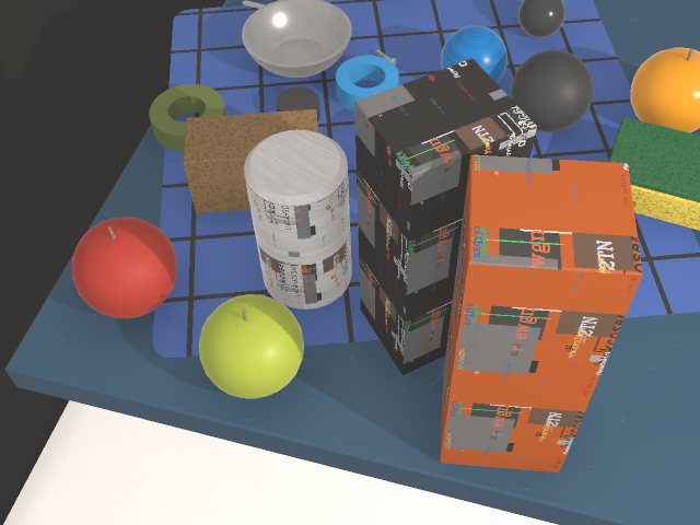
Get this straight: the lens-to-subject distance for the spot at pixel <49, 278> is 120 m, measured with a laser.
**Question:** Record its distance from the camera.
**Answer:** About 119 cm, going by the photo. Is 120 m a typo?

